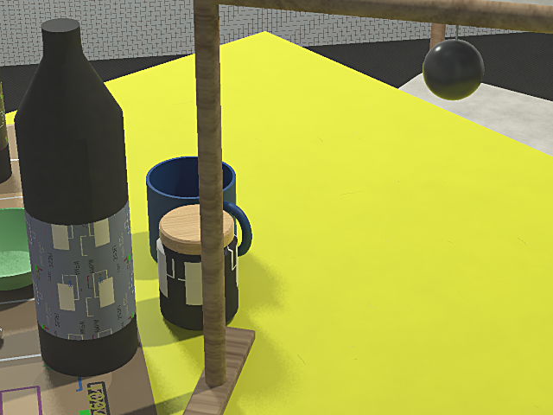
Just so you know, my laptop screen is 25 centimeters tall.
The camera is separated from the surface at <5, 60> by 355 centimeters.
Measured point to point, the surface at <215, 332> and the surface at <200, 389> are 6 centimeters apart.
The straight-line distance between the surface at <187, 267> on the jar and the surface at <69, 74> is 22 centimeters.
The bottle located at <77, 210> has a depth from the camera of 97 centimeters.
